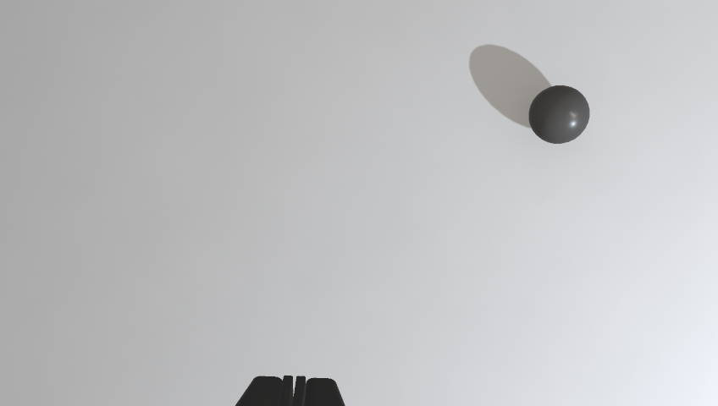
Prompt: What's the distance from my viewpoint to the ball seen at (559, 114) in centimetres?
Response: 31.5 cm.

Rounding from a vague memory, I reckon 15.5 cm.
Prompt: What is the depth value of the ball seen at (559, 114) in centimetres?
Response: 31.5 cm.

